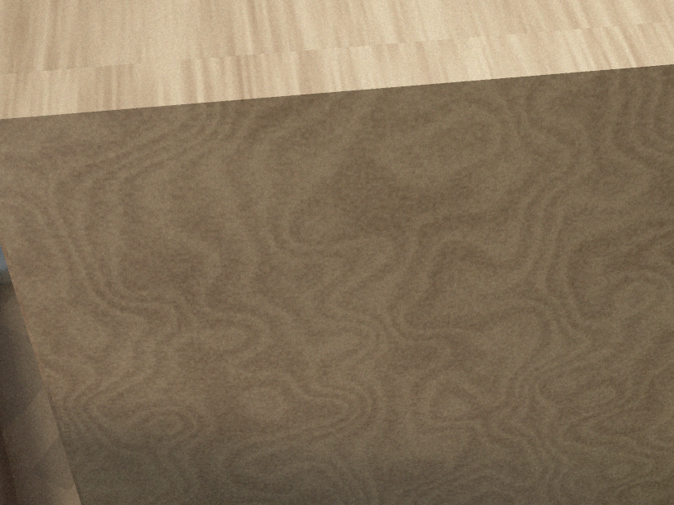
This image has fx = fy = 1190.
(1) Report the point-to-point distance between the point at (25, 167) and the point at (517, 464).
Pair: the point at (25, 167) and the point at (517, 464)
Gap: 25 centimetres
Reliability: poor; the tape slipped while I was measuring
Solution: ~20.9 centimetres.
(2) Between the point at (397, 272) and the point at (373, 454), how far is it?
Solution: ~9.1 centimetres.
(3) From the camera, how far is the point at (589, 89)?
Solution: ~28.6 centimetres.
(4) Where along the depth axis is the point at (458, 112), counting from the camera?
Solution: ~28.6 centimetres.
